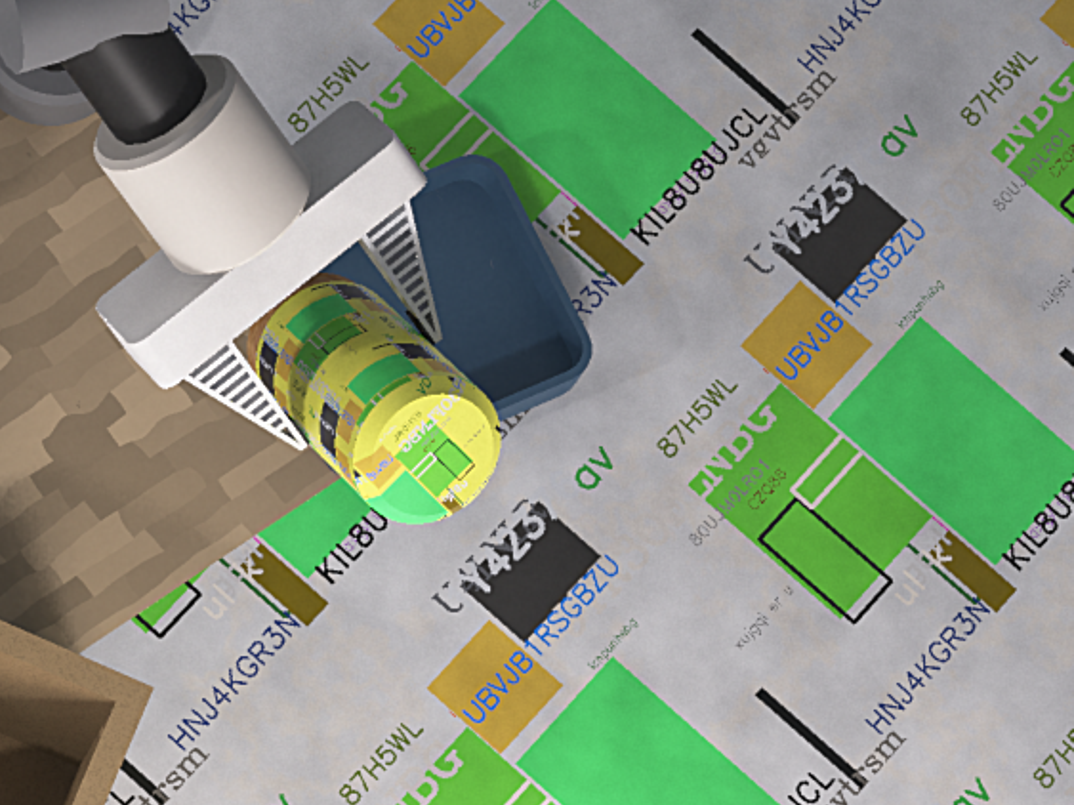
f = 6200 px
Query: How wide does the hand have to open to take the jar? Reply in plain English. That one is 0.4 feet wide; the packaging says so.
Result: The physical width of the jar comes out to 0.4 feet.
